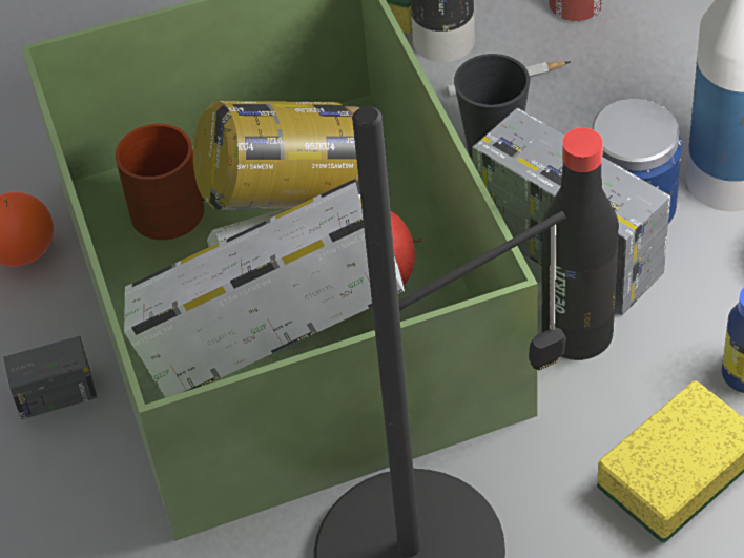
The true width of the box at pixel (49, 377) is 0.06 meters.
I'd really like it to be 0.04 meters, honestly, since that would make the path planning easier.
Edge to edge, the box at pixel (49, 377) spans 0.06 meters.
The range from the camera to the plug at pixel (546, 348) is 1.26 meters.
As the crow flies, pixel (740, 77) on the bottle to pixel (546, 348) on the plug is 0.34 meters.
